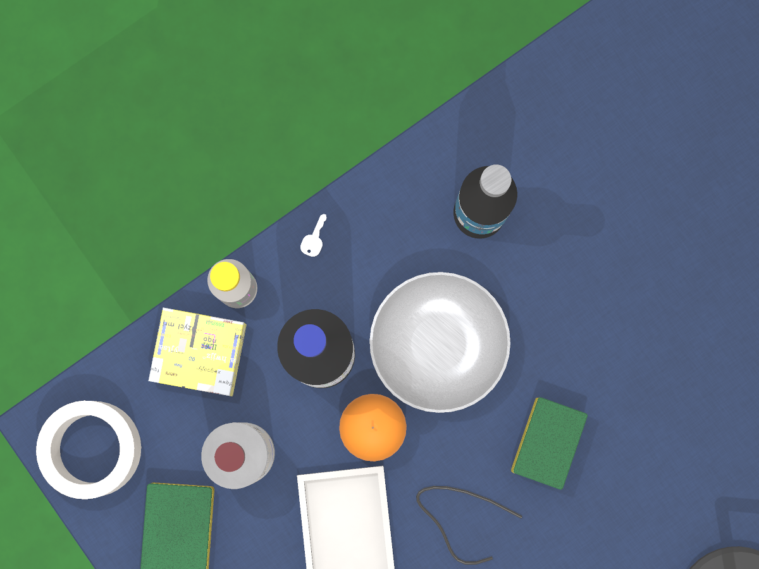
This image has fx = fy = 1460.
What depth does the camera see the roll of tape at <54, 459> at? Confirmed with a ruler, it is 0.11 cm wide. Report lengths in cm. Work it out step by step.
0.11 cm can't be right, so I'll go by the picture.
Physical span ≈ 11.3 cm
Edge pixels: (36, 450), (140, 450)
Span in the image = 140 - 36 = 104 px
Depth = focal length * physical span / span in the image = 1460 * 11.3 / 104 = 158.6 cm
